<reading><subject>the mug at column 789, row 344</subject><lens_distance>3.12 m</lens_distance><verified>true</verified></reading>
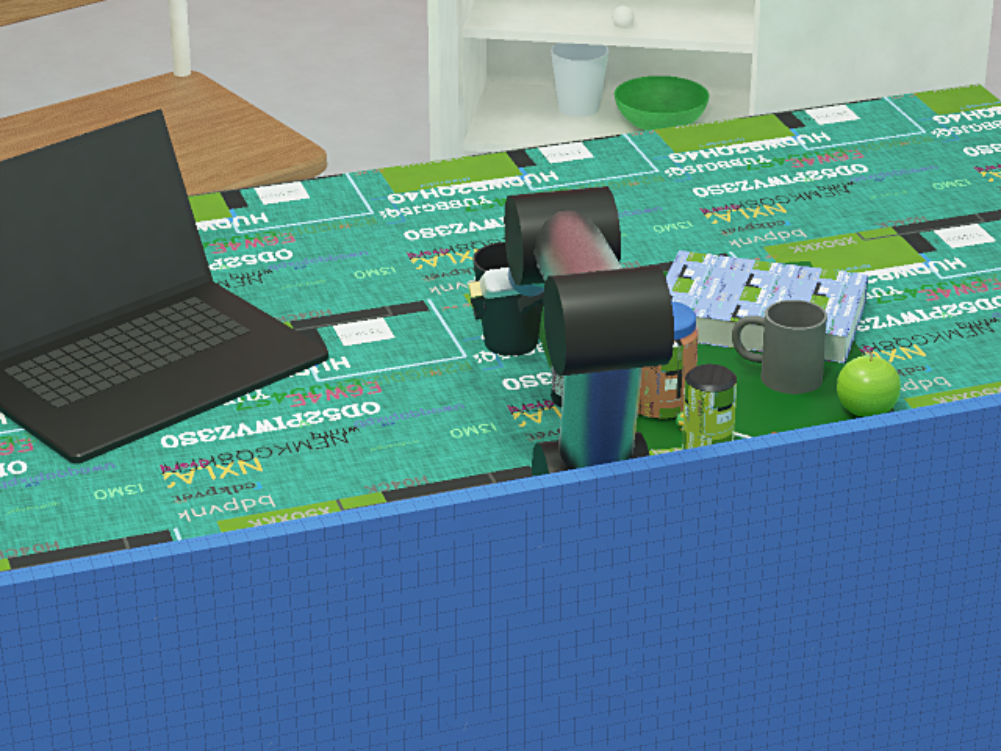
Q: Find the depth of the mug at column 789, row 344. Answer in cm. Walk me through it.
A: Depth ≈ 312.0 cm, as given
Answer: 312.0 cm
